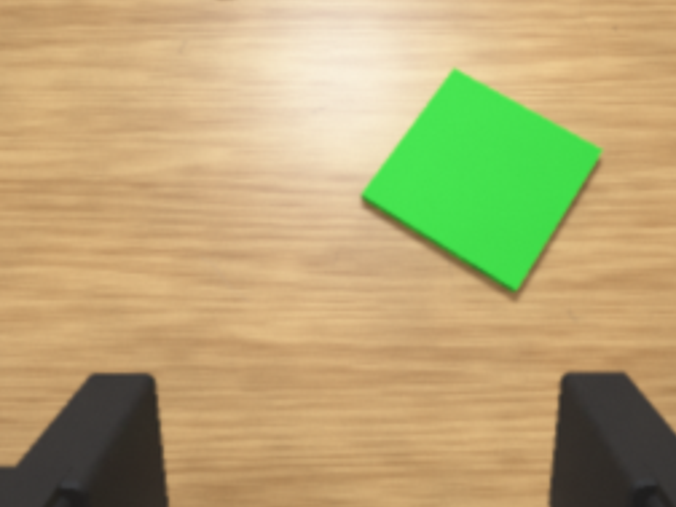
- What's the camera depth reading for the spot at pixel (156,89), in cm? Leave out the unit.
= 18.5
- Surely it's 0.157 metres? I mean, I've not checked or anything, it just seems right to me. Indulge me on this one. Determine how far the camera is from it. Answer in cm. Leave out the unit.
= 18.5
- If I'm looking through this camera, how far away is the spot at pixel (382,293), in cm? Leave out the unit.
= 16.2
